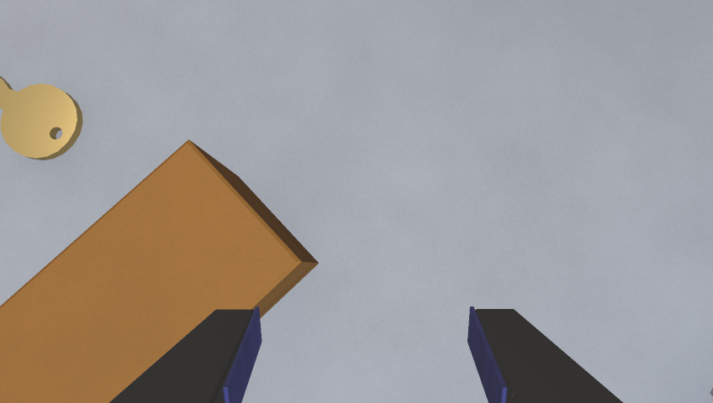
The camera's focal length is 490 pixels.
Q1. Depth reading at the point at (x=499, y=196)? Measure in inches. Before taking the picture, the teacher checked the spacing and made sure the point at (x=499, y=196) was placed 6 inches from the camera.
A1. 6 inches.

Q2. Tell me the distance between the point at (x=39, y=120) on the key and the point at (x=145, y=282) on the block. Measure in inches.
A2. About 3.3 inches.

